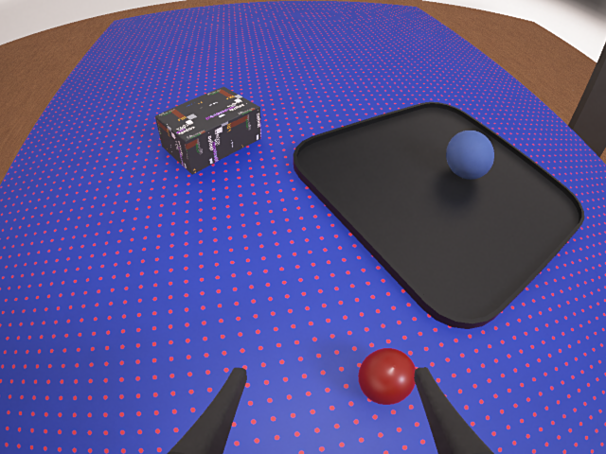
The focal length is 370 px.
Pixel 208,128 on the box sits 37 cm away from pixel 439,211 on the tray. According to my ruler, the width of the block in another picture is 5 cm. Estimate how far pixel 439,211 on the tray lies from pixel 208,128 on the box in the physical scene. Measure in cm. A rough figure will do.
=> Based on your figure, 37 cm.
